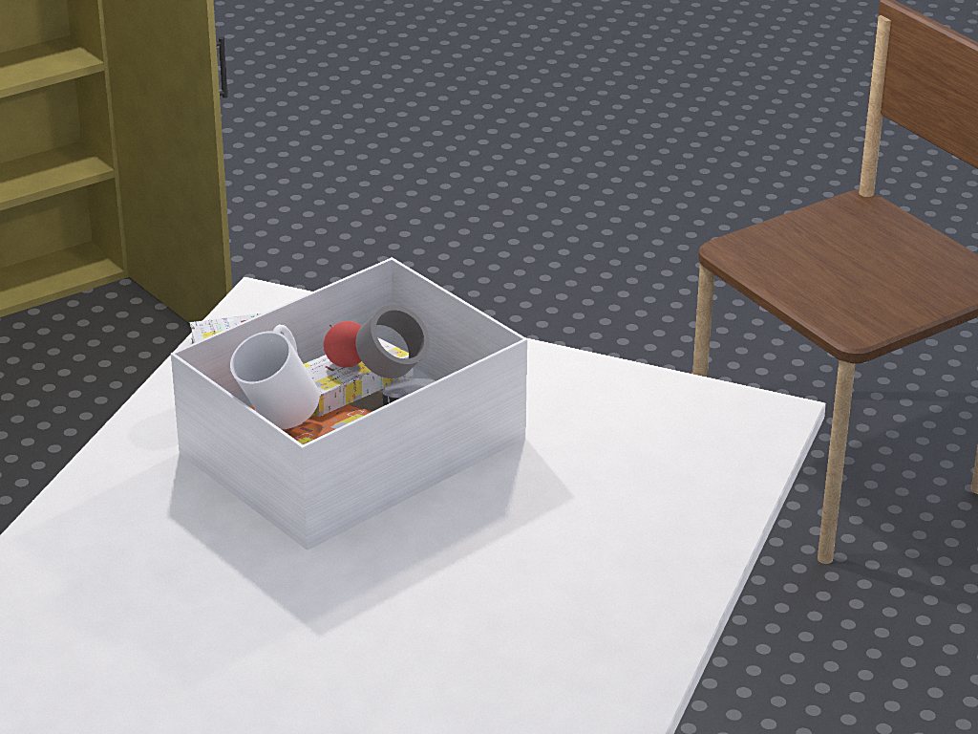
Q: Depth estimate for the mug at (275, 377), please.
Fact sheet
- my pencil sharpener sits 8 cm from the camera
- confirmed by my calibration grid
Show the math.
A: True size ≈ 8.5 cm
Edge pixels: (246, 394), (303, 366)
Apparent size = sqrt((303 - 246)^2 + (394 - 366)^2) = 64 px
Focal length ≈ 2250 px
Distance from the camera = focal length * true size / apparent size = 2250 * 8.5 / 64 = 298.8 cm
